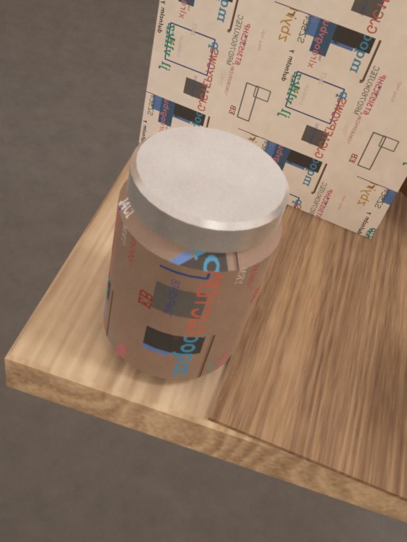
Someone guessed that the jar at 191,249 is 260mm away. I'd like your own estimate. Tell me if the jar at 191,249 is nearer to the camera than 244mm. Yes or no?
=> yes
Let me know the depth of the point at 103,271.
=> Close to 307mm.
